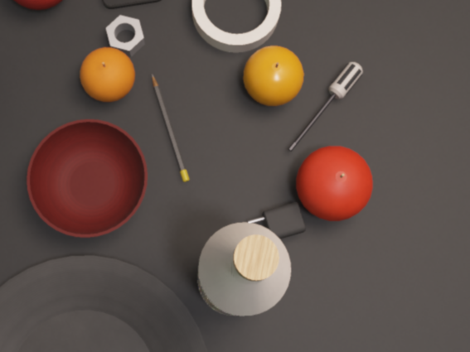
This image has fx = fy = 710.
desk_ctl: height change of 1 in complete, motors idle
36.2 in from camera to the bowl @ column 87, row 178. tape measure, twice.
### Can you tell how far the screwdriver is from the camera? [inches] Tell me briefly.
The depth is 36.7 in.

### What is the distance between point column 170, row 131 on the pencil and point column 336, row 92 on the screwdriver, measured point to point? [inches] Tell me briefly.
It comes to 8.8 in.

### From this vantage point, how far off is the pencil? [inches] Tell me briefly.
The camera is 36.7 in from the pencil.

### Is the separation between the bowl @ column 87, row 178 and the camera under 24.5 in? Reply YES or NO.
NO

